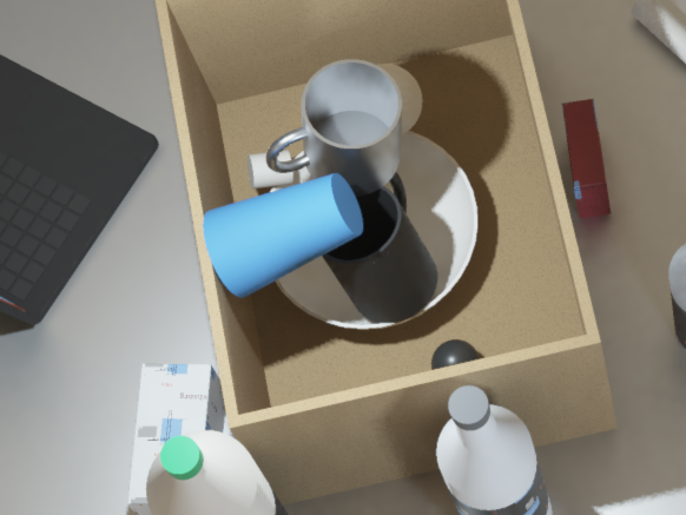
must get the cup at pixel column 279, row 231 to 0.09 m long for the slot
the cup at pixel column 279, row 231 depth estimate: 2.07 m
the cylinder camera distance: 2.26 m
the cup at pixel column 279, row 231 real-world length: 0.13 m
